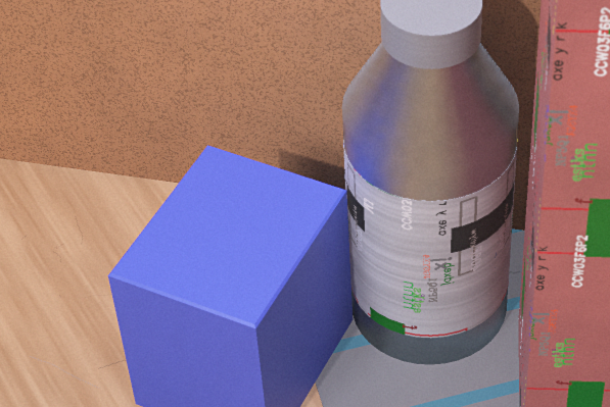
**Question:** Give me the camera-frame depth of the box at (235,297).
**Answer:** 19 inches

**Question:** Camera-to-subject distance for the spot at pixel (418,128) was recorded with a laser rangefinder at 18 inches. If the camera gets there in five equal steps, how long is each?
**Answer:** 3.6 inches

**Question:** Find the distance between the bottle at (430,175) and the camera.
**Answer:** 18.2 inches

